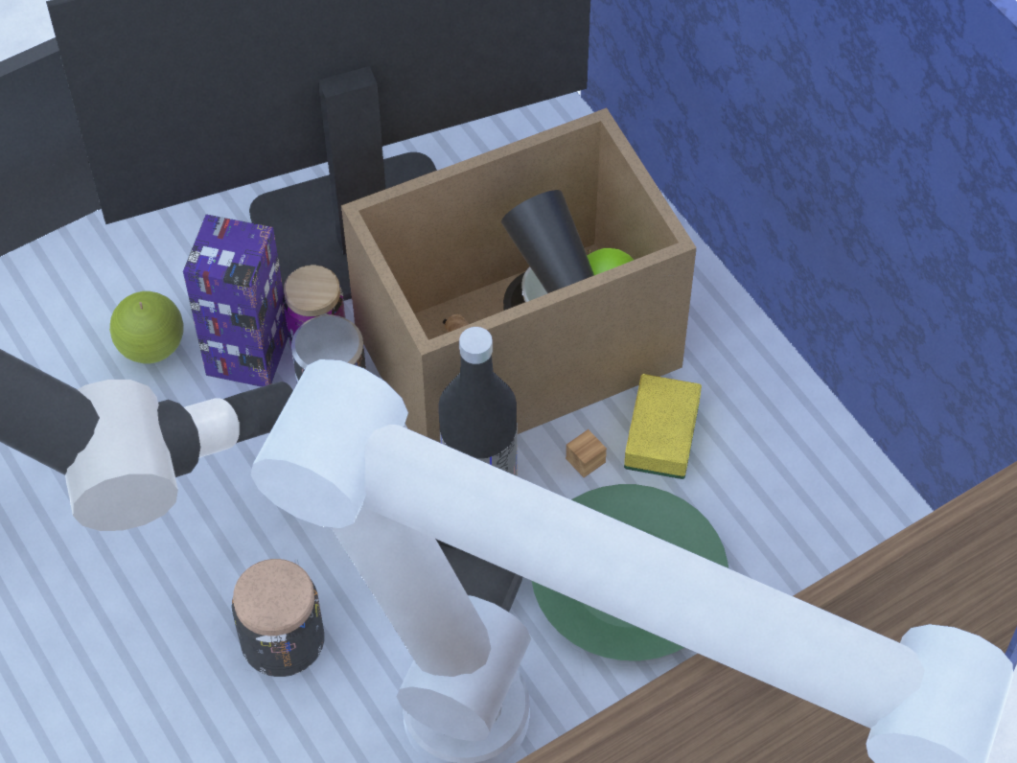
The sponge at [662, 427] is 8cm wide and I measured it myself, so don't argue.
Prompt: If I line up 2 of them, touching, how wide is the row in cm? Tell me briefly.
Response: That comes to 16cm.

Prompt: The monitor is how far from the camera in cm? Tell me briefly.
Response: The depth is 265cm.

